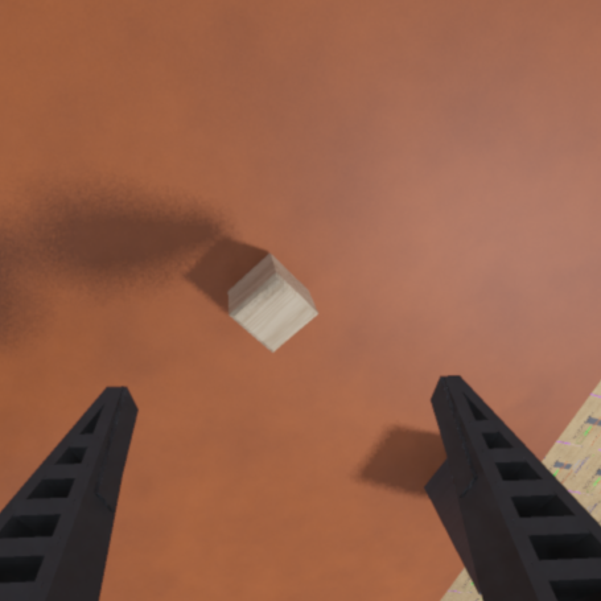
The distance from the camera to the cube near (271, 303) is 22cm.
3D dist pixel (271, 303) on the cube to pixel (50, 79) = 14.4cm
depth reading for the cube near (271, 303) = 22cm
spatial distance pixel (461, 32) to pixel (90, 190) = 20.1cm
